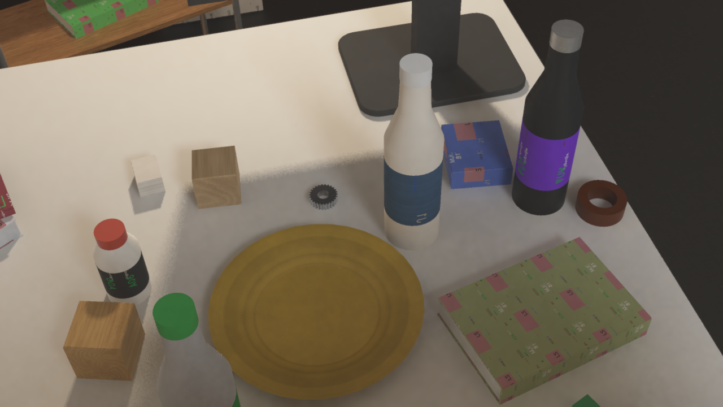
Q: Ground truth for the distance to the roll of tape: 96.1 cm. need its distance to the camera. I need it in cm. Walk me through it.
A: Distance from the camera = 96.1 cm (from the question)
So the depth is 96.1 cm.
